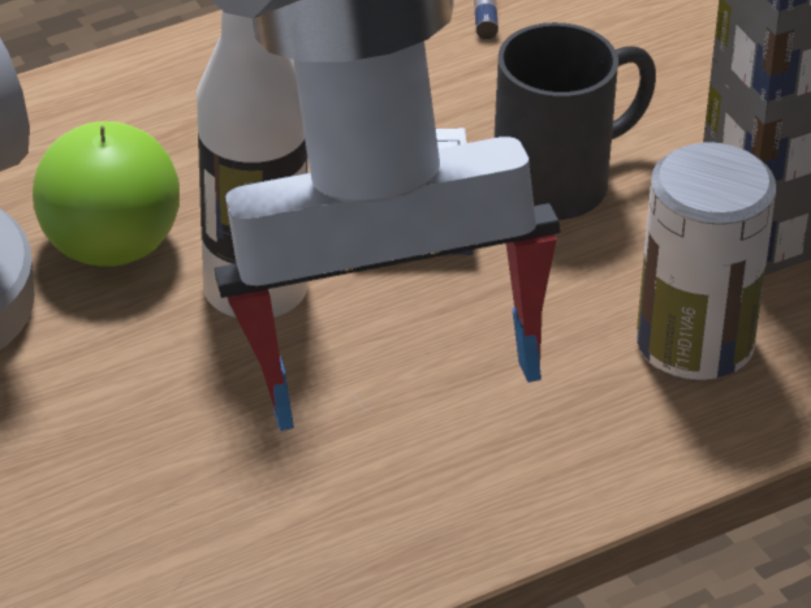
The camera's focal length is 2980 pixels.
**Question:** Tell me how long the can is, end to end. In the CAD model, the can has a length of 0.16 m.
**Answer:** 0.16 m.

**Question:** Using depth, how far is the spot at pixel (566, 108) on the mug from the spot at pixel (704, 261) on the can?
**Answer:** 0.19 m.

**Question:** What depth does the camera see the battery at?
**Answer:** 2.26 m.

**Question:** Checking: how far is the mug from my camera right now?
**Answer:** 2.03 m.

